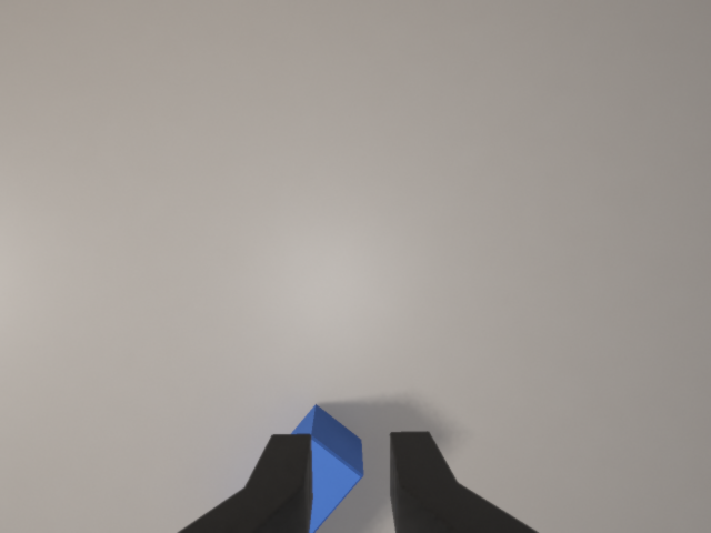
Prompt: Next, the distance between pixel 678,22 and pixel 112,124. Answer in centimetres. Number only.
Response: 37.3

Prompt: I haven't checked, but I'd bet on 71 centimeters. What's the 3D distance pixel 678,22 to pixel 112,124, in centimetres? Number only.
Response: 37.3

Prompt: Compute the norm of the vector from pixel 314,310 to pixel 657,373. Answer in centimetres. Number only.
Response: 24.2

